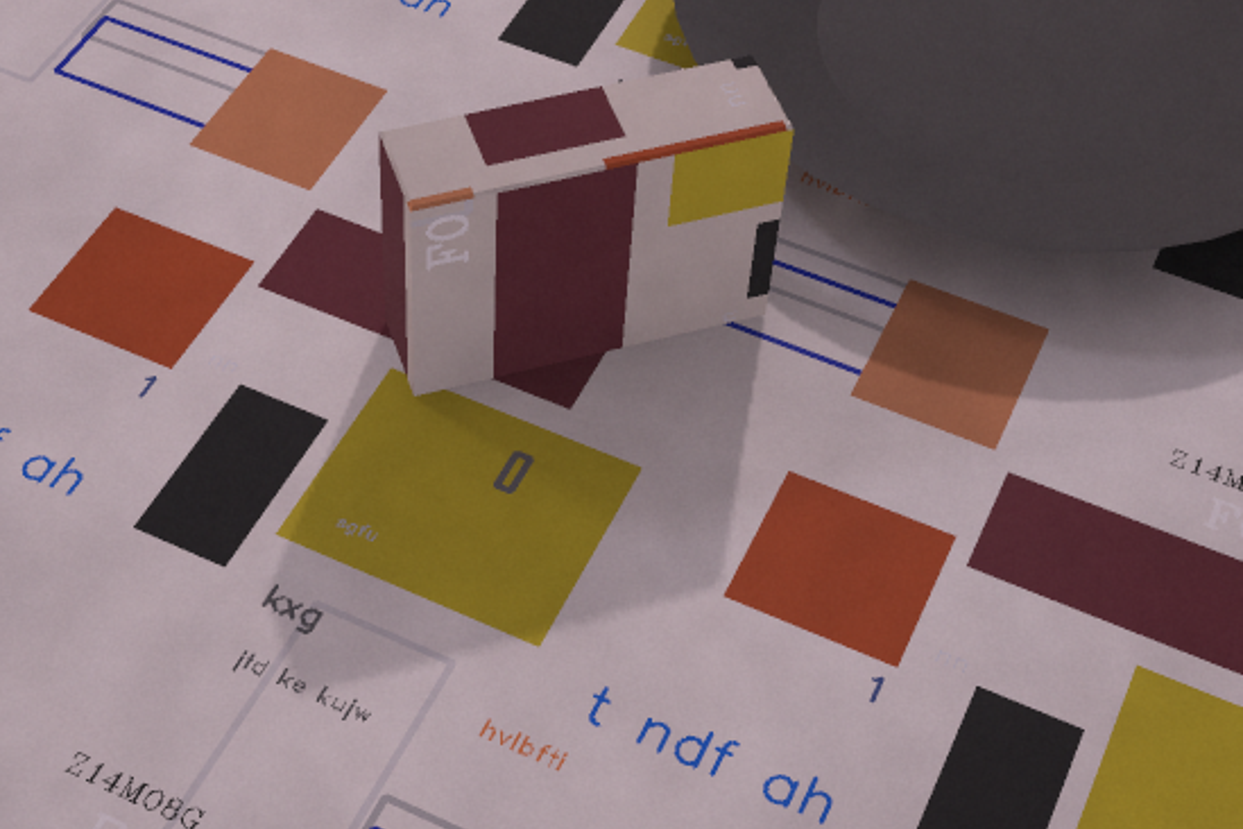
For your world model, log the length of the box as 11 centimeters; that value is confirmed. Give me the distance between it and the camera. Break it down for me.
True size ≈ 11.0 cm (given)
Edge pixels: (384, 266), (785, 183)
Size in the image = √((785 − 384)² + (266 − 183)²) = 409 px
Focal length ≈ 2300 px
Depth = focal length × true size ÷ size in the image = 2300 × 11.0 ÷ 409 = 61.9 cm
